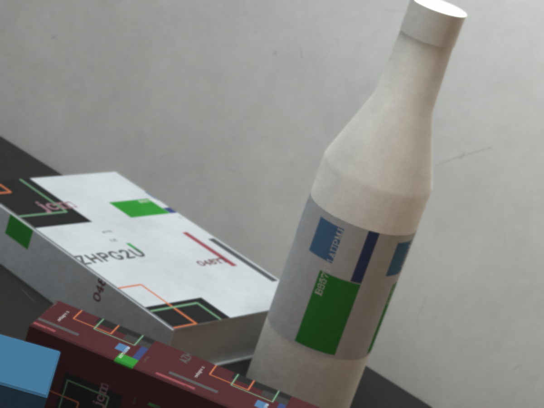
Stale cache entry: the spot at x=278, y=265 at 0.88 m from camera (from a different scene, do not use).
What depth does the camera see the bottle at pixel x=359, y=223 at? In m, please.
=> 0.82 m.
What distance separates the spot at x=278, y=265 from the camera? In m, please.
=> 1.23 m.
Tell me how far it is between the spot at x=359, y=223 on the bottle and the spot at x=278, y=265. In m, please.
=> 0.42 m.
